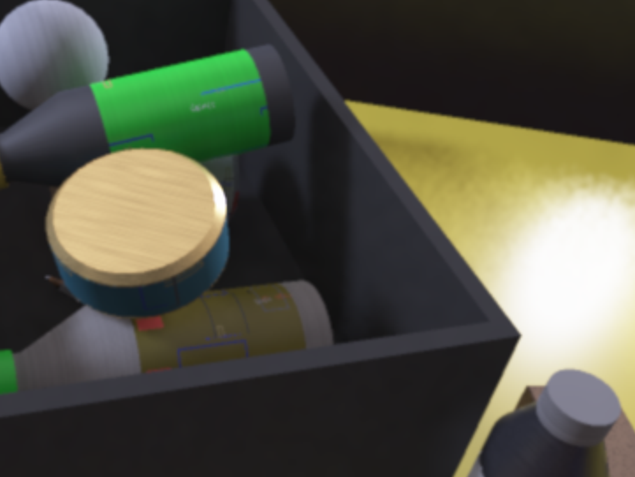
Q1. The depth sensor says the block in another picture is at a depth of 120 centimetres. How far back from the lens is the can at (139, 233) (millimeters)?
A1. Close to 413 millimeters.

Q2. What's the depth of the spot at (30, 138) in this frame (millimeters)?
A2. Approximately 462 millimeters.

